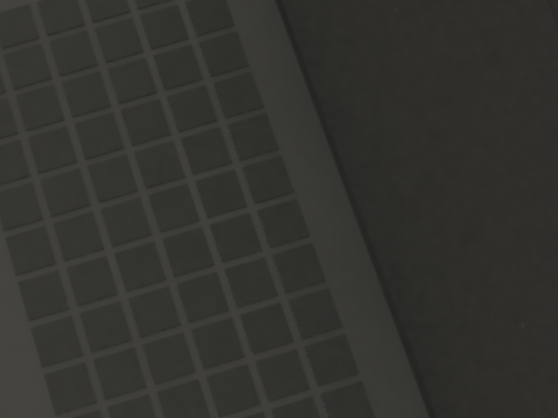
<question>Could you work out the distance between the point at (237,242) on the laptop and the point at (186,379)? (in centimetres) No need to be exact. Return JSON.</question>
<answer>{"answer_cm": 6}</answer>
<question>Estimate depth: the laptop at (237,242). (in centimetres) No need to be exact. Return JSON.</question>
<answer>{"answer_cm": 63}</answer>
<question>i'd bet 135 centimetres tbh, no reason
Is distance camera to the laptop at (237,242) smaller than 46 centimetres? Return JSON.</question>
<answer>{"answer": false}</answer>
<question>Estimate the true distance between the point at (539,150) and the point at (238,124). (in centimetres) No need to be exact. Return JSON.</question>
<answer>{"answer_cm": 20}</answer>
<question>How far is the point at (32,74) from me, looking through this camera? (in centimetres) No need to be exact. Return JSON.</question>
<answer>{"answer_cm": 66}</answer>
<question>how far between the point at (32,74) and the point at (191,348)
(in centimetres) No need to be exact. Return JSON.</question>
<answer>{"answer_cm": 13}</answer>
